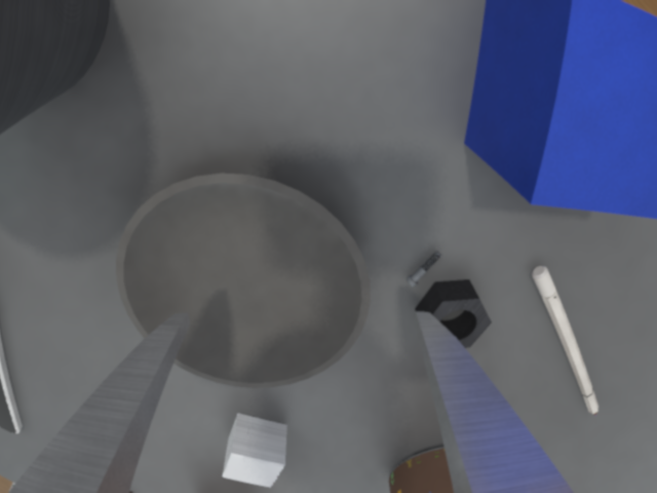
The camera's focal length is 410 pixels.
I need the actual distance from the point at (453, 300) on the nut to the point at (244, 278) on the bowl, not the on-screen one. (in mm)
I get 79 millimetres.

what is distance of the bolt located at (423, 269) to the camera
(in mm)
Looks like 153 millimetres.

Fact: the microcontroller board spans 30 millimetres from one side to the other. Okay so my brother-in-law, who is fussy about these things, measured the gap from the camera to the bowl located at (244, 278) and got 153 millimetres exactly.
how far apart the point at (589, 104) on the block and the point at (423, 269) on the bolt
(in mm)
Straight line: 91 millimetres.

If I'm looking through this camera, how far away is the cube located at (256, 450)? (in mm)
The camera is 183 millimetres from the cube located at (256, 450).

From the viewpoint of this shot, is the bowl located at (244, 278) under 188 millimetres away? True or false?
true

